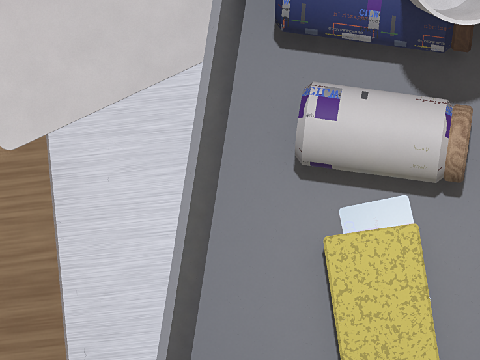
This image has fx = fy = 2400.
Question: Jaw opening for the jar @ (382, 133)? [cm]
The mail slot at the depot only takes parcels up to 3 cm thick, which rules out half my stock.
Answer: 6 cm, roughly.

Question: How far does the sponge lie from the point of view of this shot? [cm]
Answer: Roughly 178 cm.

